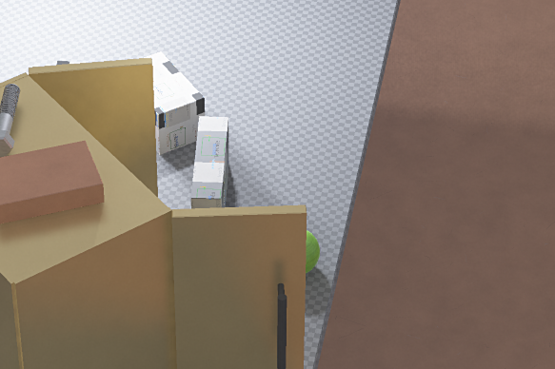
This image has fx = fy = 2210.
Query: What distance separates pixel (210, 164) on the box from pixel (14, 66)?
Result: 0.44 metres
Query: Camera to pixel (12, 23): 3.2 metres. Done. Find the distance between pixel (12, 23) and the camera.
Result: 3.2 metres
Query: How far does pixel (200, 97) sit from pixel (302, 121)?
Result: 0.16 metres
